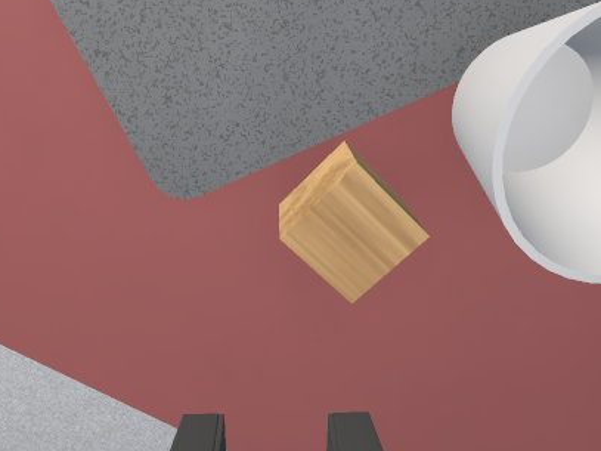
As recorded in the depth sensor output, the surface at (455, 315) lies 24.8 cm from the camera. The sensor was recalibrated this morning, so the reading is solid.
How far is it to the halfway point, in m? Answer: 0.124
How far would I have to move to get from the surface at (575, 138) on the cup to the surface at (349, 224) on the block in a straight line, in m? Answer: 0.101
